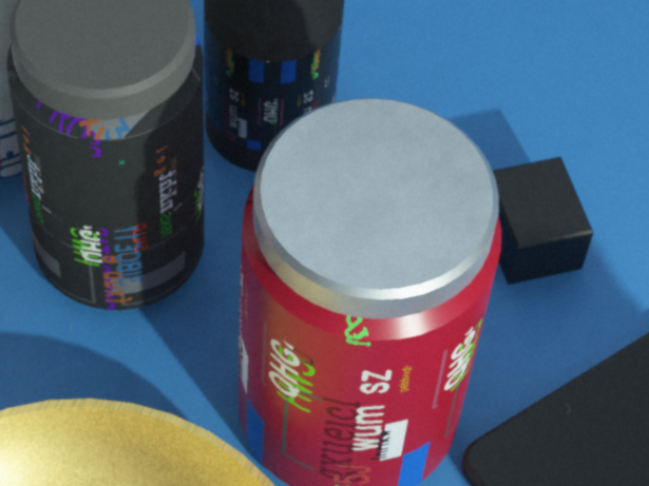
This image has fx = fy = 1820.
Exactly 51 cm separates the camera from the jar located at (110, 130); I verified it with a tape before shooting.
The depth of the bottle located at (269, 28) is 57 cm.
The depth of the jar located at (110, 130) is 51 cm.
